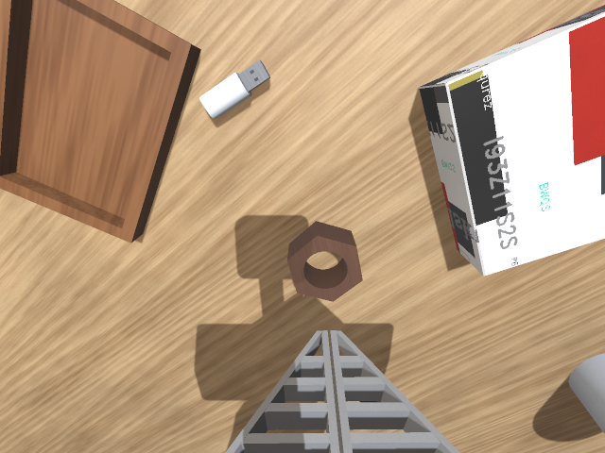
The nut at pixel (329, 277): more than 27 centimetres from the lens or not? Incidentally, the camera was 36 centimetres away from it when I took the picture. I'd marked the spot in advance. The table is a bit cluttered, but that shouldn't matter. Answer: yes
